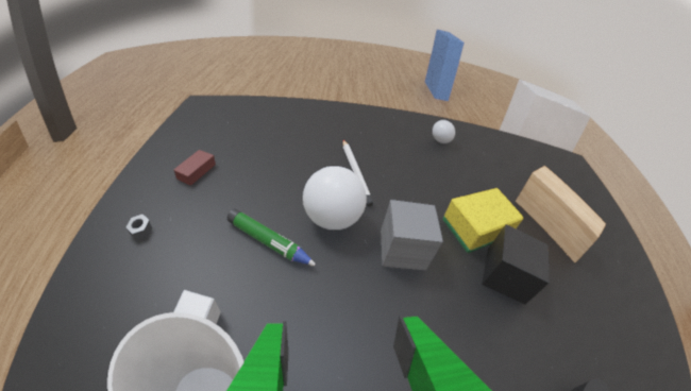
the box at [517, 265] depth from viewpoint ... 10.2 in
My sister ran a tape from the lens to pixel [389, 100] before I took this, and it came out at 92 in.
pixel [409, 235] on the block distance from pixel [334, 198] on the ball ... 2.8 in
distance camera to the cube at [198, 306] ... 7.5 in
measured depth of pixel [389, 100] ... 92 in
